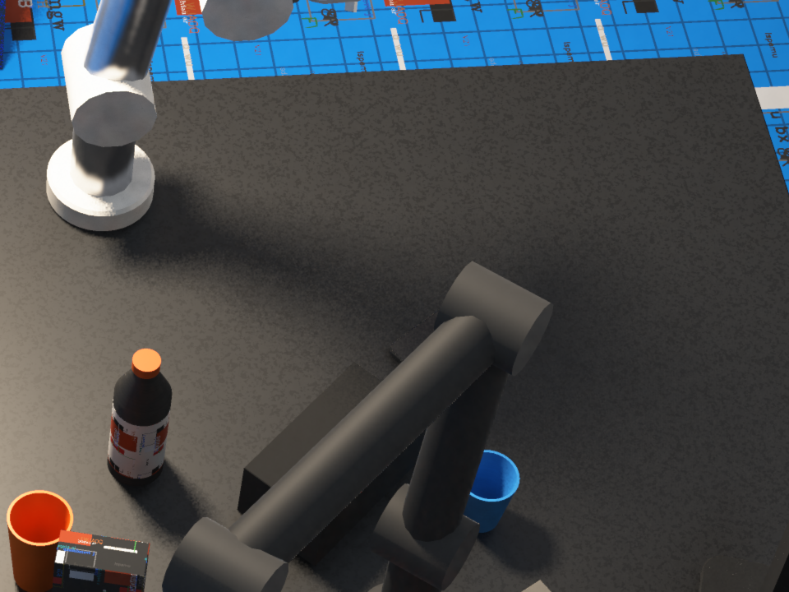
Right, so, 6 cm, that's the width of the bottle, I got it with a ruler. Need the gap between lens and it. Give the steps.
True size = 6.0 cm (given)
Edge pixels: (112, 414), (168, 420)
Size in pixels = √((168 - 112)² + (420 - 414)²) = 56 px
Focal length ≈ 3050 px
Depth = focal length · true size / size in pixels = 3050 · 6.0 / 56 = 326.8 cm
